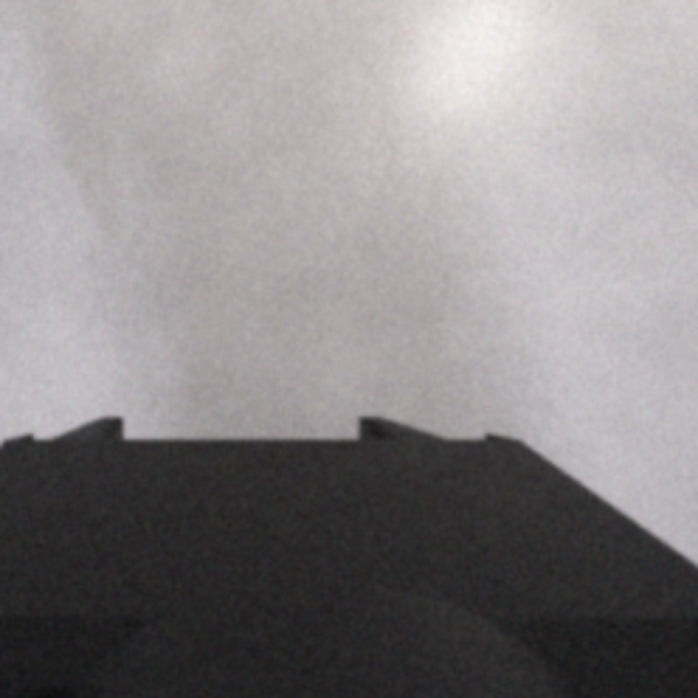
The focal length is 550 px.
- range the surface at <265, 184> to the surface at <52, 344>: 4 in
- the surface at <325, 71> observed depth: 9 in
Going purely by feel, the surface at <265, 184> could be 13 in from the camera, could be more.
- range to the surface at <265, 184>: 9 in
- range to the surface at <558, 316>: 9 in
